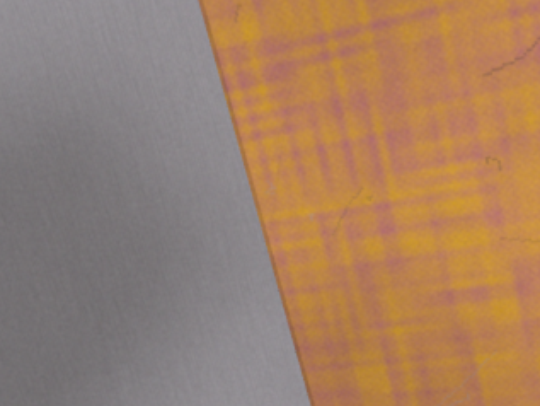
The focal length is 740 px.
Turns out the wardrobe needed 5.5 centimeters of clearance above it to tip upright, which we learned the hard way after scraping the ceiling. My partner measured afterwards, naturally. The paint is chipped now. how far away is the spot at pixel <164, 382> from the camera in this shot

Relative to the camera, the spot at pixel <164, 382> sits at a depth of 121.1 centimeters.

